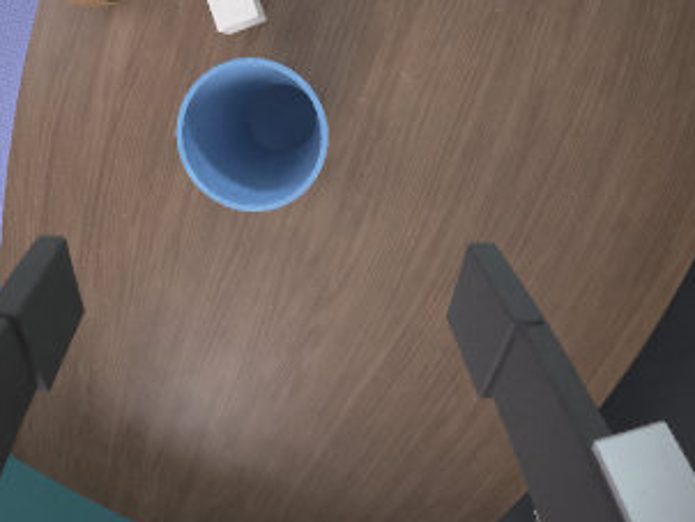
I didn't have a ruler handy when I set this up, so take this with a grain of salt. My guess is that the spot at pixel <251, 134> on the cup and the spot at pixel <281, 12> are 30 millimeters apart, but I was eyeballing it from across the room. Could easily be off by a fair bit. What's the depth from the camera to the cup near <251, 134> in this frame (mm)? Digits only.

299

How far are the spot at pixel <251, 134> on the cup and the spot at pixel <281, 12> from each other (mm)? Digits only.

86

